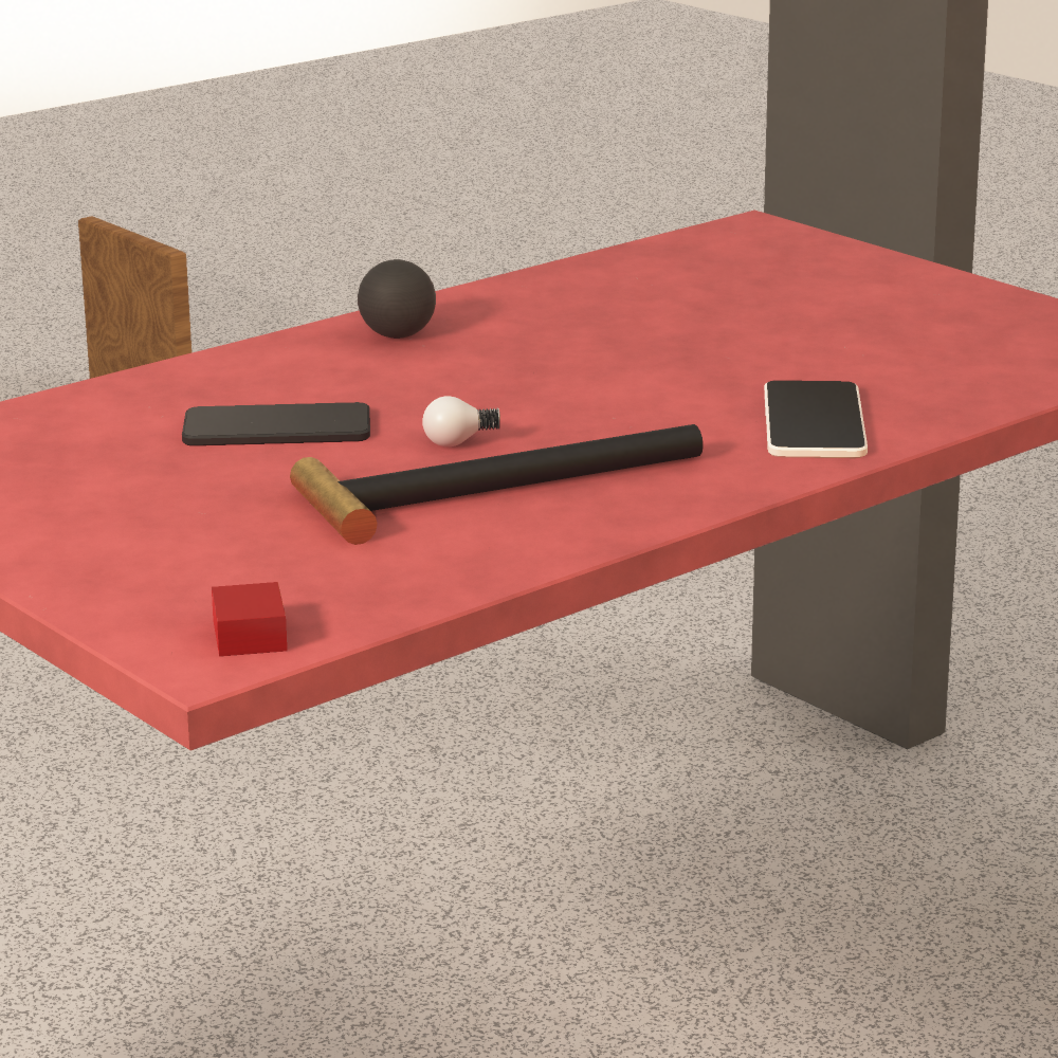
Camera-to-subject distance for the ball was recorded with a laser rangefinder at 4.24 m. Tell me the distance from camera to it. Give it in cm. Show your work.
Distance = 424.0 cm, as given
There's nothing to calculate: the depth is 424.0 cm.
